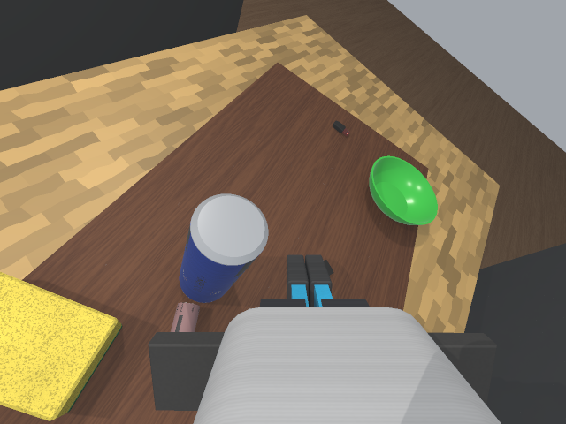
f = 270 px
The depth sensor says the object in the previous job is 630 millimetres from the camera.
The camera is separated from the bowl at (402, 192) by 475 millimetres.
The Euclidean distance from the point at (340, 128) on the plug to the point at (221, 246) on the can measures 389 millimetres.
